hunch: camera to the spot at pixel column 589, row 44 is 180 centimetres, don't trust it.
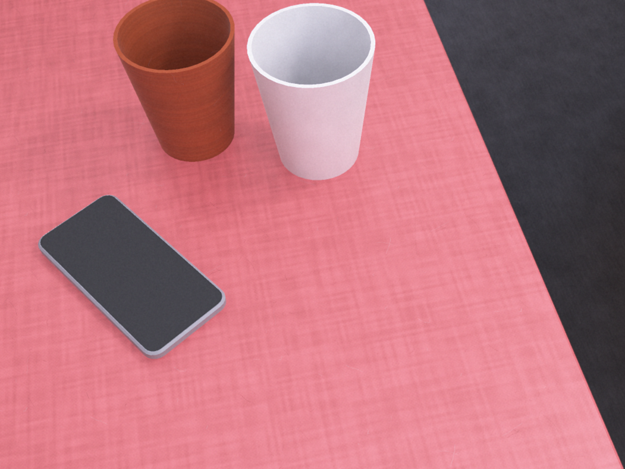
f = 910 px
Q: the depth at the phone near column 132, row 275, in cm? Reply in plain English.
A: Roughly 65.2 centimetres from the viewpoint.
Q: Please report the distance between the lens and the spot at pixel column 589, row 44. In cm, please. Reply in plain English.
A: Close to 218.1 centimetres.
